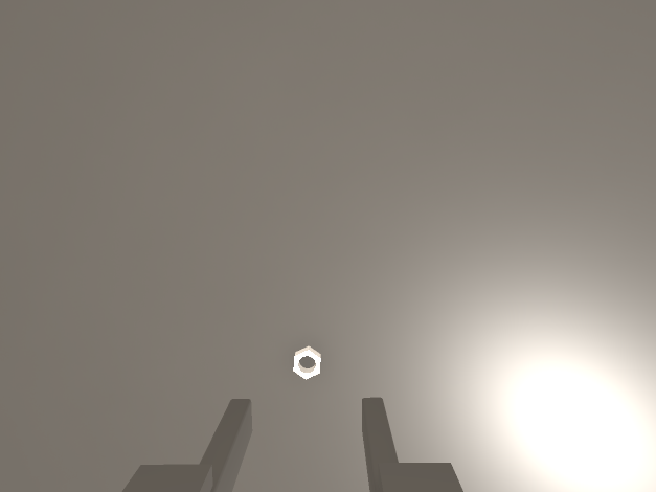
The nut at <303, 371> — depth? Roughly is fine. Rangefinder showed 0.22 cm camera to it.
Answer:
It looks closer to 0.22 m, so I'd double-check that 0.22 cm.
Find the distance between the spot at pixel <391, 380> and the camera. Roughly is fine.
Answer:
The camera is 0.23 m from the spot at pixel <391, 380>.
